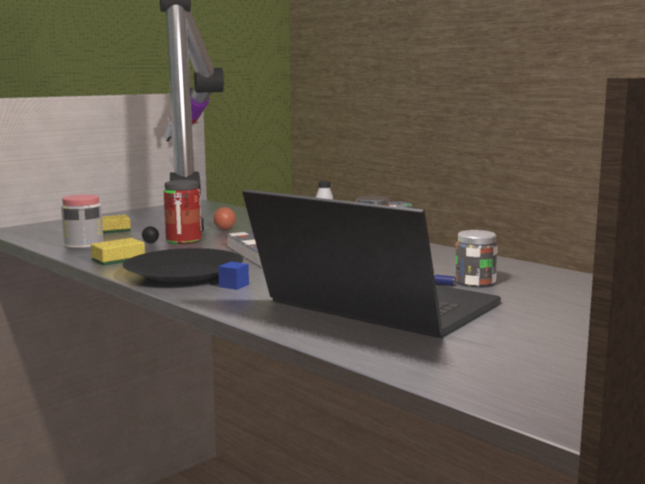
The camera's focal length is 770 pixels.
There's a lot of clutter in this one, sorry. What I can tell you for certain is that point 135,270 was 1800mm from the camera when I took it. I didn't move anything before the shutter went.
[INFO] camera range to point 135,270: 1800mm
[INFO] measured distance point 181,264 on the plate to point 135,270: 143mm
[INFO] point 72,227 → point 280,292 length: 778mm
